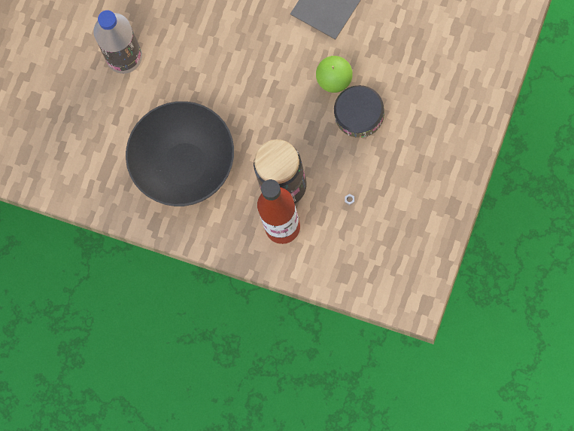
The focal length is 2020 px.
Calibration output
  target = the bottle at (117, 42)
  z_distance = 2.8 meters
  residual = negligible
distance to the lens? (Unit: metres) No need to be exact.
2.8 meters
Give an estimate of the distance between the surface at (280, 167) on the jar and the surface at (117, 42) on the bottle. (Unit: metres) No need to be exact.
0.3 meters
